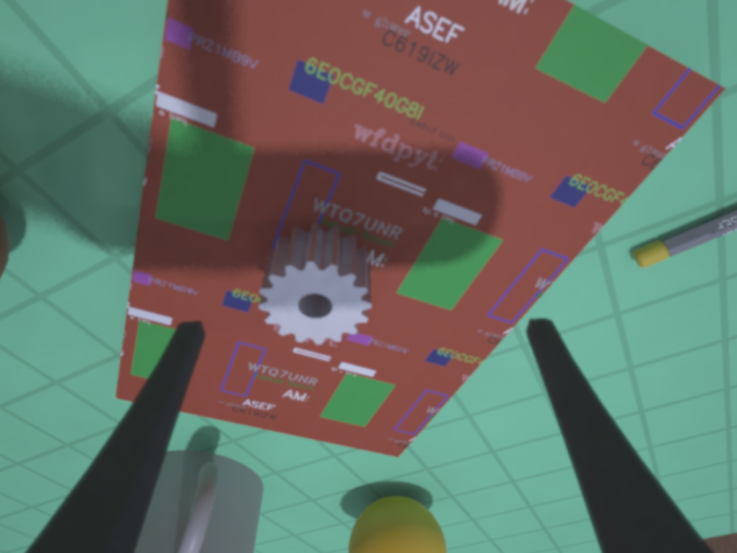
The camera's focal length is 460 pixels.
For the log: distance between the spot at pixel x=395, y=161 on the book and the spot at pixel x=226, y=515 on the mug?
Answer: 236 millimeters.
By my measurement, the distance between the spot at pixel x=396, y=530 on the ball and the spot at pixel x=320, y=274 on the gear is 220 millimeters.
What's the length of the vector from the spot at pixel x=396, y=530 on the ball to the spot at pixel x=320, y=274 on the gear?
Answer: 220 millimeters.
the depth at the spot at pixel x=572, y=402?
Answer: 102 millimeters.
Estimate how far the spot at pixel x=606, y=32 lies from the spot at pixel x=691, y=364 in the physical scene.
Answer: 198 millimeters.
